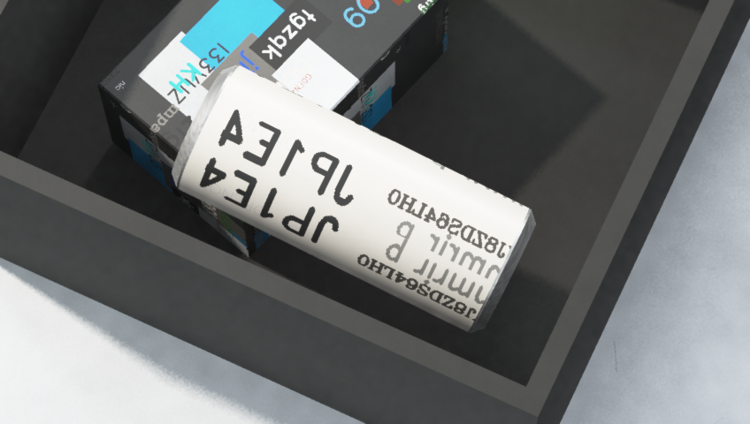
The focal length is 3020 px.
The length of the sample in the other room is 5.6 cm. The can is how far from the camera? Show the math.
Physical size ≈ 13.3 cm
Edge pixels: (194, 120), (510, 276)
Size in the image = sqrt((510 - 194)^2 + (276 - 120)^2) = 352 px
Depth = focal length * physical size / size in the image = 3020 * 13.3 / 352 = 114.1 cm
